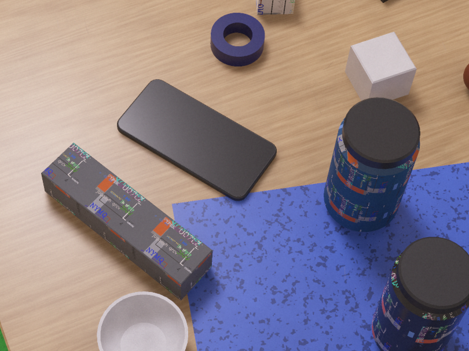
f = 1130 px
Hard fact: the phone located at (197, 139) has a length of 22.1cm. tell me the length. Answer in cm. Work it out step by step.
Physical span ≈ 22.1 cm, as given
Answer: 22.1 cm
